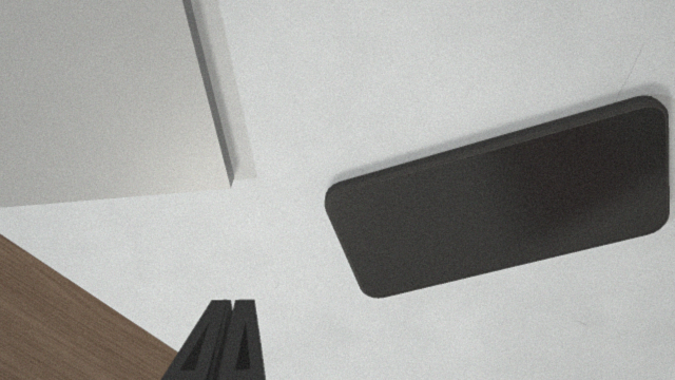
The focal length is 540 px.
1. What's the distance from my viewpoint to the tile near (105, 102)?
about 207 millimetres
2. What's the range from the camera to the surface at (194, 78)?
about 201 millimetres
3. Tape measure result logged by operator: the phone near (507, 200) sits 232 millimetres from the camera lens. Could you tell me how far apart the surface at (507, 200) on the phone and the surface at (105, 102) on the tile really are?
about 170 millimetres
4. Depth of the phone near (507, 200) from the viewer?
232 millimetres
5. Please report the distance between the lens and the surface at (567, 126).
about 213 millimetres
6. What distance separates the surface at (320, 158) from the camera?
about 231 millimetres
